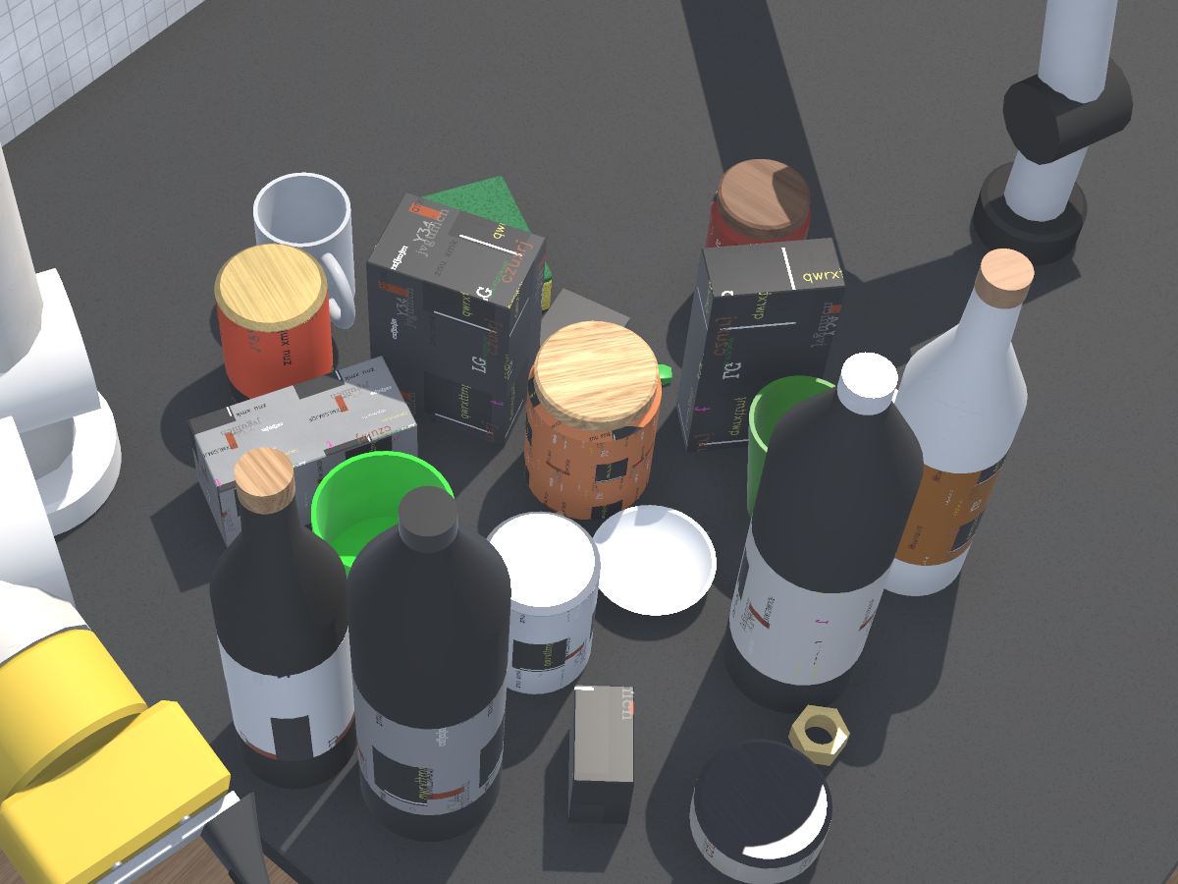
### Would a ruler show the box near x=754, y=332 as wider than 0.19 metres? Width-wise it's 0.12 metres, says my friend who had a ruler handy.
No

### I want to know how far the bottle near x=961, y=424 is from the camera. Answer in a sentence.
In camera coordinates, the bottle near x=961, y=424 has a depth of 1.59 metres.

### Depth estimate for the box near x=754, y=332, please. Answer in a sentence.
The z-distance from the camera to the box near x=754, y=332 is 1.73 metres.

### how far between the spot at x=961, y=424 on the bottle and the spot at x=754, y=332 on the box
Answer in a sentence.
Between the spot at x=961, y=424 on the bottle and the spot at x=754, y=332 on the box, the distance is 0.22 metres.

